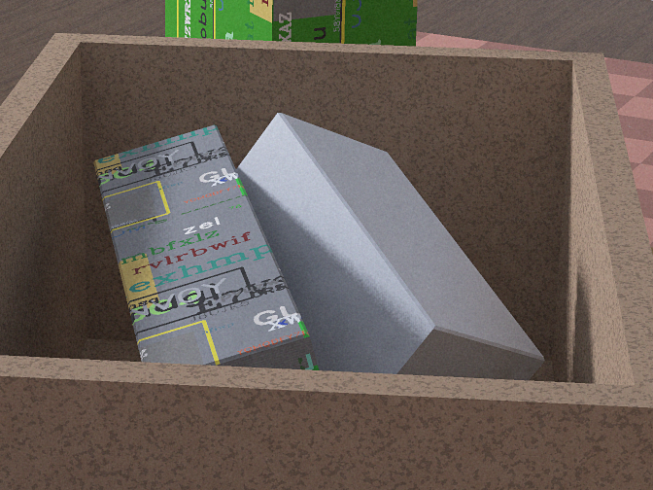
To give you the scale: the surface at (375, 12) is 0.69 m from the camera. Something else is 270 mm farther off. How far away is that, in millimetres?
It works out to 960 mm.

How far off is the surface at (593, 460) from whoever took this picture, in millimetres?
That's 396 mm.

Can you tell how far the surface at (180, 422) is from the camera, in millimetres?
It's 399 mm away.

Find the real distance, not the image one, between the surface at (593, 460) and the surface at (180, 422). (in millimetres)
Straight line: 82 mm.

